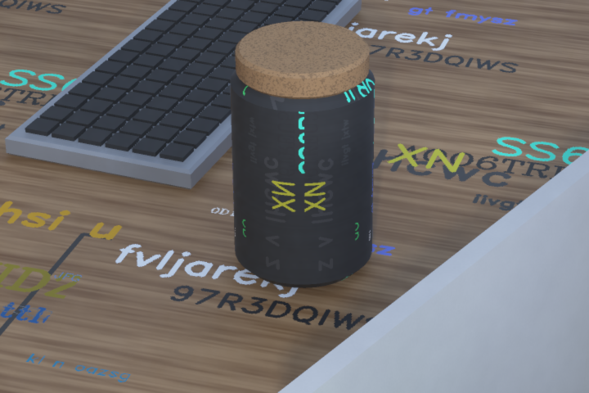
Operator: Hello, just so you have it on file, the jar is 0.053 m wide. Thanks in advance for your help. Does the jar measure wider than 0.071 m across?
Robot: No
